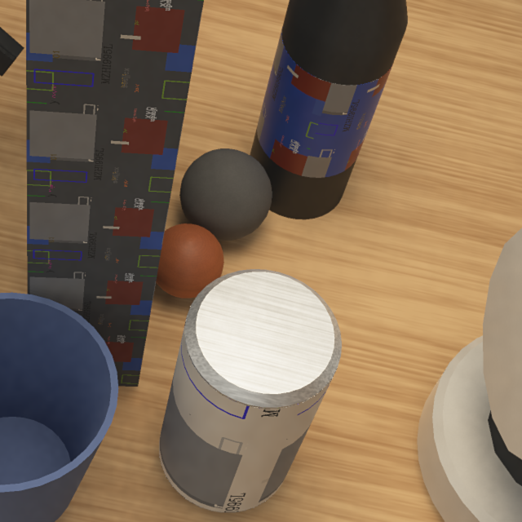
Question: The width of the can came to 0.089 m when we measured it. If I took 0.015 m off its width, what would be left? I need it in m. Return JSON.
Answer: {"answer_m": 0.074}

